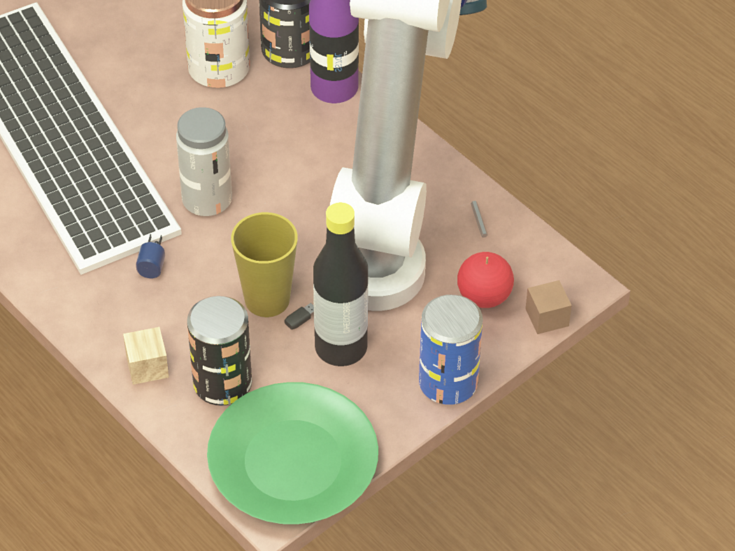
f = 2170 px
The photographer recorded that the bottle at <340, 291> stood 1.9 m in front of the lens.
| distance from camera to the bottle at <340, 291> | 1.9 m. |
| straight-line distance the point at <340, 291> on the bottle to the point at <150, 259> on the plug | 0.2 m. |
